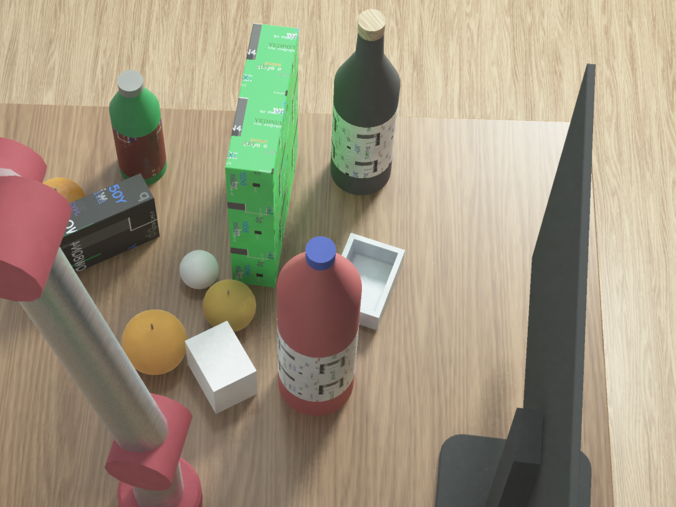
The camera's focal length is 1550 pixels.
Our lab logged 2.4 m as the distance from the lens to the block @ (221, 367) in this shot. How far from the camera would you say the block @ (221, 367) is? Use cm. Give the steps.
Distance ~ 240.0 cm (from the question)
Answer: 240.0 cm
